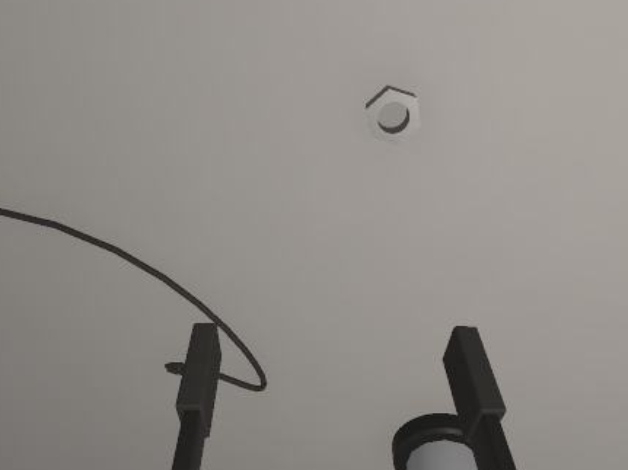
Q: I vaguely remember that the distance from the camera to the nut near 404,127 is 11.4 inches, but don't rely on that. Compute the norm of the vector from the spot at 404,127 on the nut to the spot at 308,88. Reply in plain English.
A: It comes to 2.7 inches.
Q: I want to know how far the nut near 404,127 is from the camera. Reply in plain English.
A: It's about 12.1 inches away.
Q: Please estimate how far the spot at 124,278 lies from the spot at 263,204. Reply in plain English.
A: About 5.6 inches.
